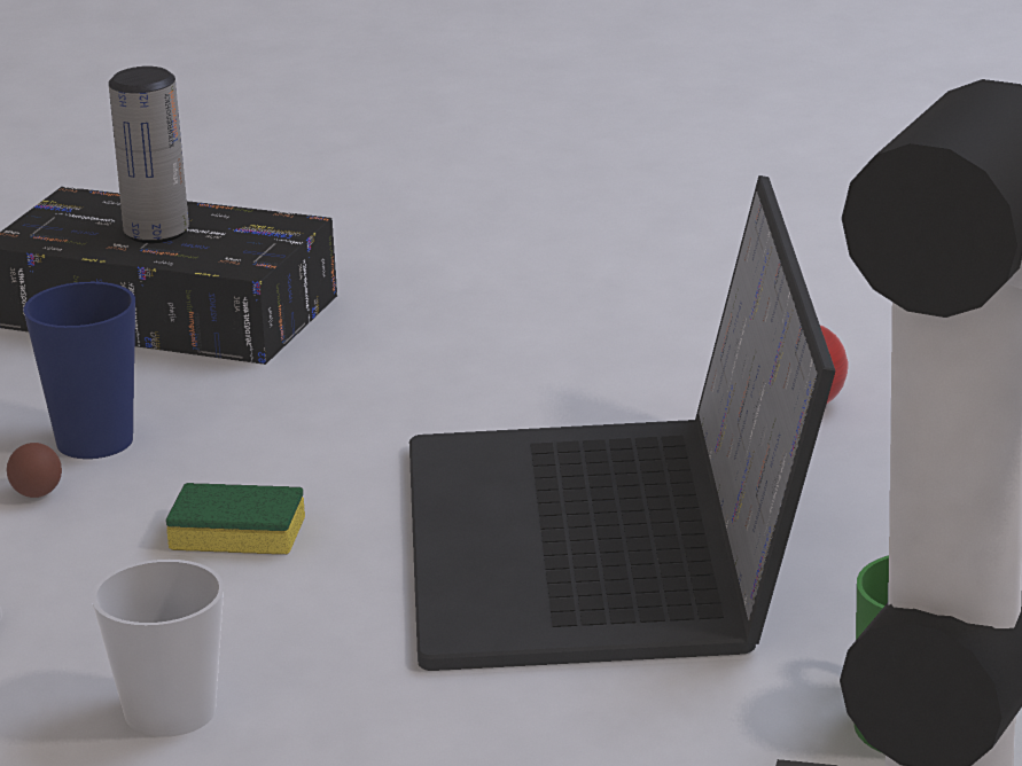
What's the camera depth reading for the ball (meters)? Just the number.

2.1

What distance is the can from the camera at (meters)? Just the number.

2.32

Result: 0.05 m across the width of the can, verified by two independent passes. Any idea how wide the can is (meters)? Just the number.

0.05

